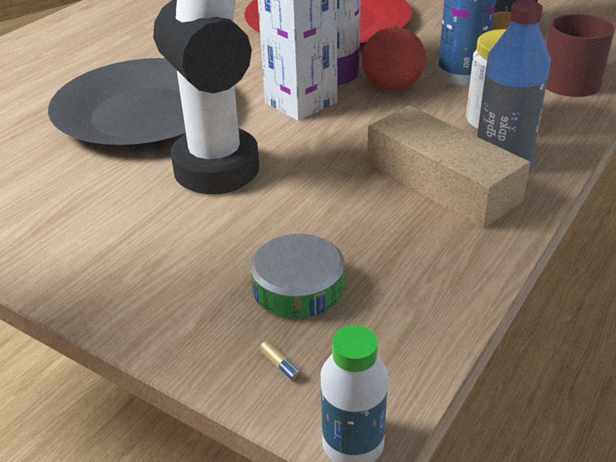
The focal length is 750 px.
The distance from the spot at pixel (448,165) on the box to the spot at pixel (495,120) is 3.5 inches.
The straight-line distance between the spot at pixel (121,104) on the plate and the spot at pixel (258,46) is 9.6 inches.
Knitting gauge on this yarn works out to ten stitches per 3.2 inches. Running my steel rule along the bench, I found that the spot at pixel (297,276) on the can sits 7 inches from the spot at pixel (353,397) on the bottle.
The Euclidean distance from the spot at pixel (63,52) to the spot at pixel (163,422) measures 25.3 inches.
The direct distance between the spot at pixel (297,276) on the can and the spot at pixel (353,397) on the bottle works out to 7 inches.
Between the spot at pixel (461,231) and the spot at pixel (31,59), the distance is 27.6 inches.
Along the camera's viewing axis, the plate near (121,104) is 38.2 inches out.
